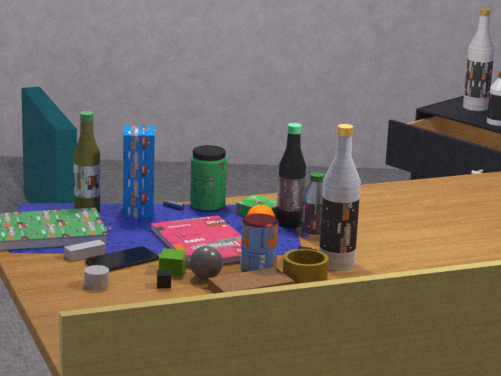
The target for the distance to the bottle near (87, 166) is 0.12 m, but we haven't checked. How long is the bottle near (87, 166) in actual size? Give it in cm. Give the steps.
Distance ≈ 310.0 cm
Edge pixels: (87, 111), (87, 207)
Size in pixels = 207 − 111 = 96 px
Focal length ≈ 1380 px
Real size = distance × size in pixels / focal length = 310.0 × 96 / 1380 = 21.6 cm
